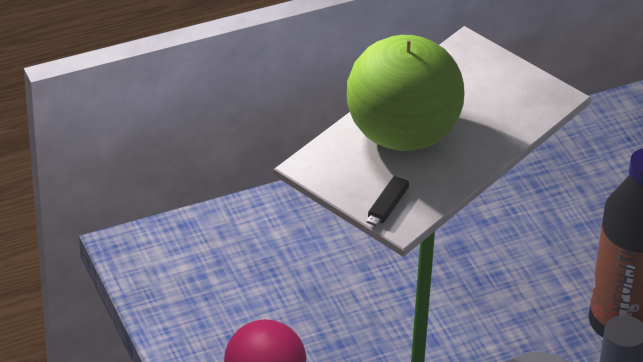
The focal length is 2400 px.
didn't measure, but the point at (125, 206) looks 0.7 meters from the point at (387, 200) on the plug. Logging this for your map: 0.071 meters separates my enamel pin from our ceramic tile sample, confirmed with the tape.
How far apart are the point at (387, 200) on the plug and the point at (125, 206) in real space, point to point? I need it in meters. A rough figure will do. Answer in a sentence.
From the point at (387, 200) on the plug to the point at (125, 206) it is 0.6 meters.
